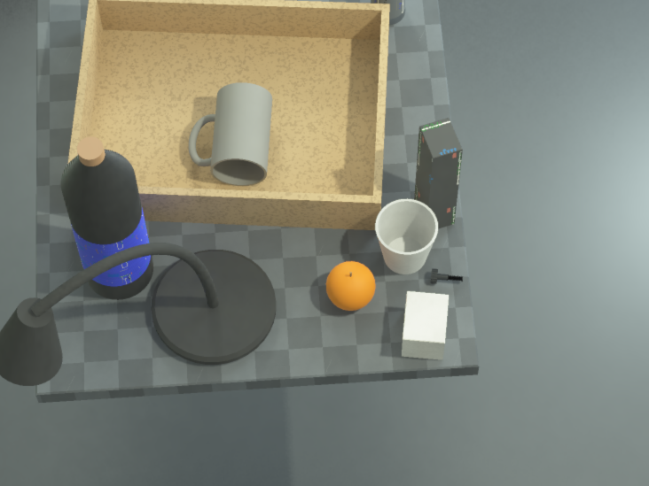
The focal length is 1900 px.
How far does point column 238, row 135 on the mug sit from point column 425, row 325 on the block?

Measured in 3D, the distance from point column 425, row 325 on the block to point column 238, row 135 on the mug is 0.35 m.

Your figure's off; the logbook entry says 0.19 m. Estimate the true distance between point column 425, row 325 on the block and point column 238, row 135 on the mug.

Straight-line distance, point column 425, row 325 on the block to point column 238, row 135 on the mug: 0.19 m.

